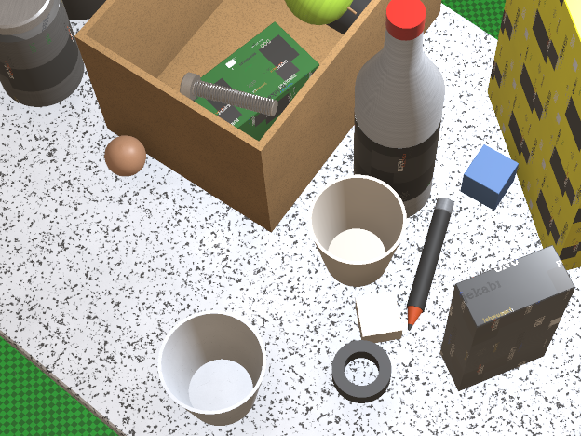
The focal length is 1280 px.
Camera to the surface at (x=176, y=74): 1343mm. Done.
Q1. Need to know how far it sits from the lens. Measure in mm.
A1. 1343mm

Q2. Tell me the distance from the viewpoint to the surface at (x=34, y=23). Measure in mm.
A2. 1209mm

